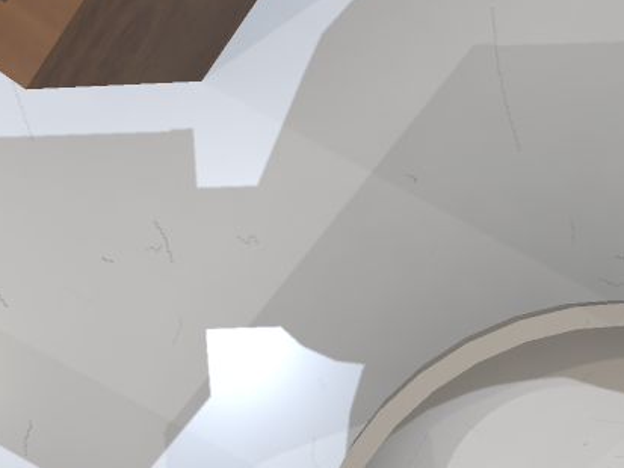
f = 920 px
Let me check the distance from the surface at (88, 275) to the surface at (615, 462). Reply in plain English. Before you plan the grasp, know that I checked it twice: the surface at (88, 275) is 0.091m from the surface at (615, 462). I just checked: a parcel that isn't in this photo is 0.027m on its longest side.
Using the given value, 0.091m.
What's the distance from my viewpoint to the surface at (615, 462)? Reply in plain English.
The camera is 0.147m from the surface at (615, 462).
